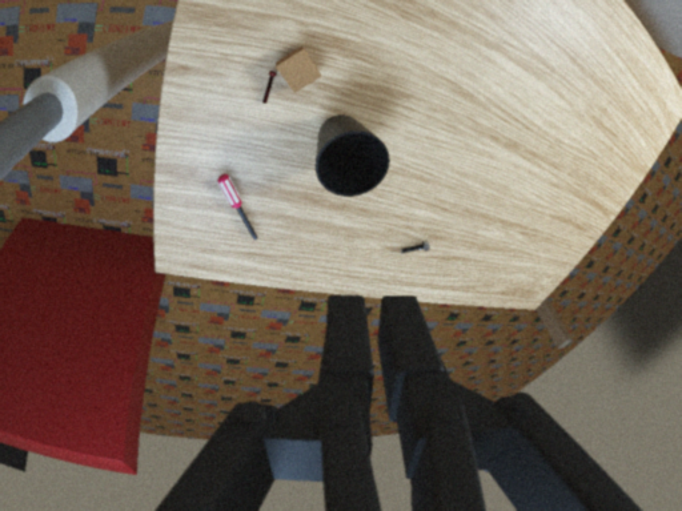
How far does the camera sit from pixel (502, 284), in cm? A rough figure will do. 72
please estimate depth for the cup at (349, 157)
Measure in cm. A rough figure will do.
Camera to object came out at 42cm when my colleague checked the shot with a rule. 42
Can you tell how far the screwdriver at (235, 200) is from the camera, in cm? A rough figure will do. 43
